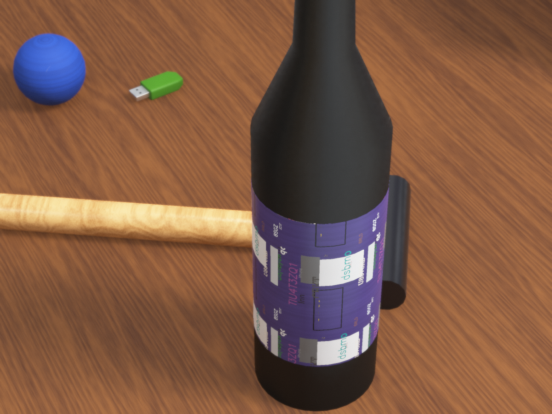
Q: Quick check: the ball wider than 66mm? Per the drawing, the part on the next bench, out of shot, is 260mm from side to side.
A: no
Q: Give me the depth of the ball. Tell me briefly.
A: The z-distance from the camera to the ball is 952mm.
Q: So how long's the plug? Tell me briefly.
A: The longest visible dimension of the plug is 45mm.
